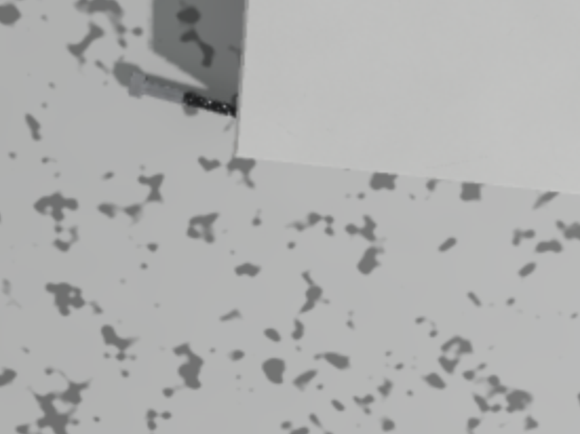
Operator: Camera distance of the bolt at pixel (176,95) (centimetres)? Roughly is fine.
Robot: Around 26 centimeters
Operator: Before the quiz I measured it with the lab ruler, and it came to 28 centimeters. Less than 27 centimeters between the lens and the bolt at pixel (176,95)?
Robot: No
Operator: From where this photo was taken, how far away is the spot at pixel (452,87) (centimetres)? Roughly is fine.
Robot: Around 25 centimeters
